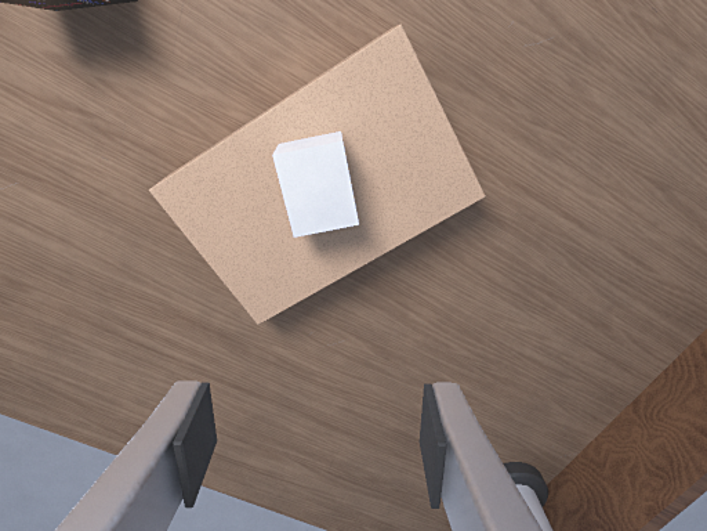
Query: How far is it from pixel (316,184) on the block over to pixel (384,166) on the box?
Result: 7 centimetres
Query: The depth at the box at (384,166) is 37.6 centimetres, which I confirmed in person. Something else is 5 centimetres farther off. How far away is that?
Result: 42.6 centimetres
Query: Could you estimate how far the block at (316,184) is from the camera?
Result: 33.4 centimetres
